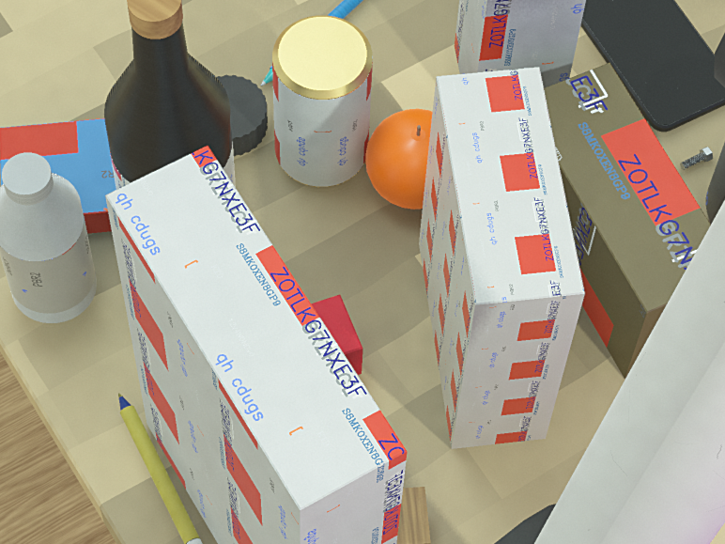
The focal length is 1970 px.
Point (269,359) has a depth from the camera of 99 cm.
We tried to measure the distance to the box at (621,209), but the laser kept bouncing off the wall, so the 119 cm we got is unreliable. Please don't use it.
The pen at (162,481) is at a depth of 127 cm.
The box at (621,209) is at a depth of 127 cm.
